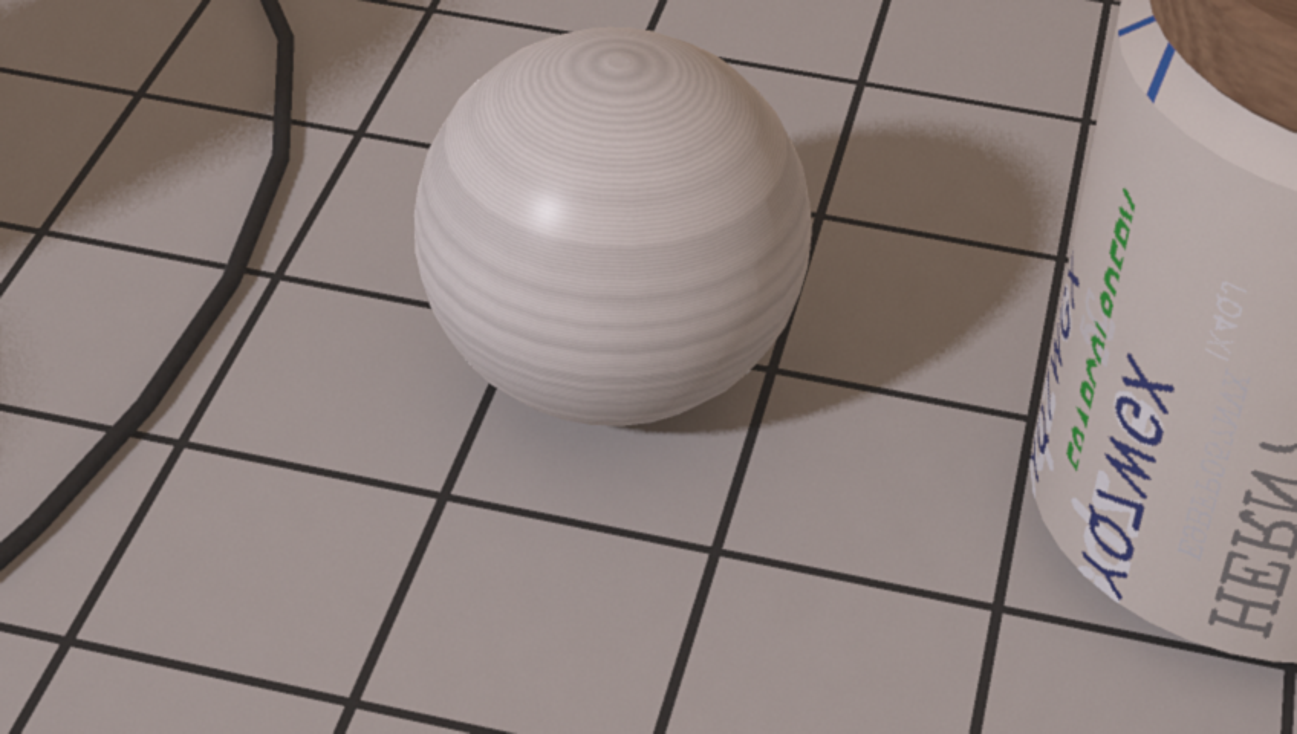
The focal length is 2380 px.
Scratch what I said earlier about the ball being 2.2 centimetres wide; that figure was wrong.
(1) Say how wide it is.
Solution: 6.5 centimetres.
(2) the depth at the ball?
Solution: 36.9 centimetres.
